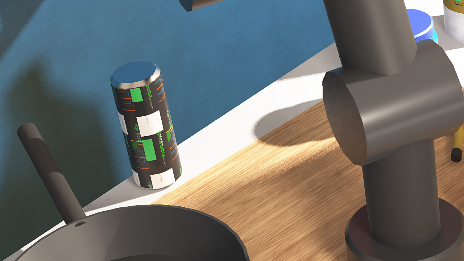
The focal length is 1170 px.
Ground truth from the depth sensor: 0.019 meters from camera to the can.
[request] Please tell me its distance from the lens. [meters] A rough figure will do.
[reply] It looks closer to 1.2 meters, so I'd double-check that 0.019 meters.
